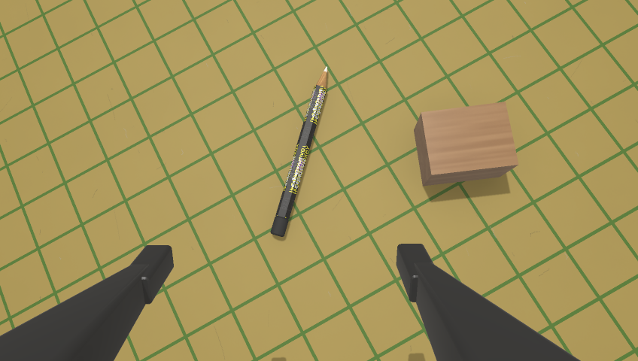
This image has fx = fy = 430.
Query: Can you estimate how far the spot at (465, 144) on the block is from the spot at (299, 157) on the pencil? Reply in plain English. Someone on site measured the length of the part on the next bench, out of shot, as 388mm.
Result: Straight-line distance, the spot at (299, 157) on the pencil to the spot at (465, 144) on the block: 121mm.
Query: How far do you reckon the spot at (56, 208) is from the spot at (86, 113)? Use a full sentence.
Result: The direct distance between the spot at (56, 208) and the spot at (86, 113) works out to 83mm.
